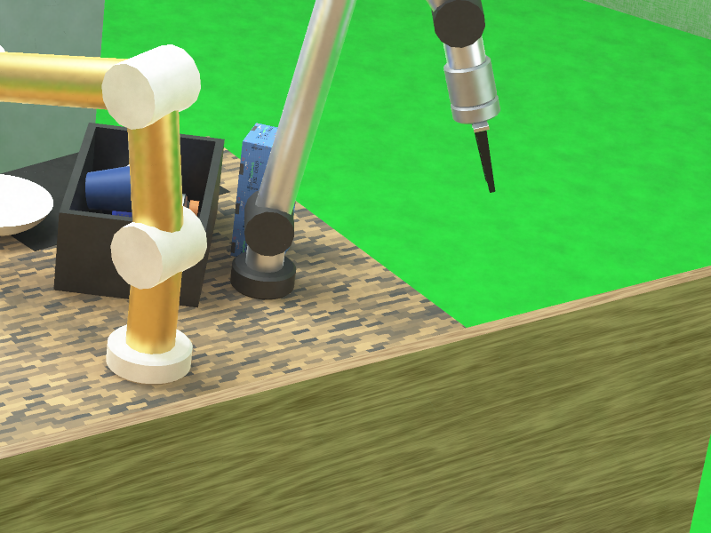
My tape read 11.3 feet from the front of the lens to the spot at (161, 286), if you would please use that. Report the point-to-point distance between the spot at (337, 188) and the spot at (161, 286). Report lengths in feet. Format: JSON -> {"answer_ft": 8.1}
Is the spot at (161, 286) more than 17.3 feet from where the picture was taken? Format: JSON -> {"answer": false}
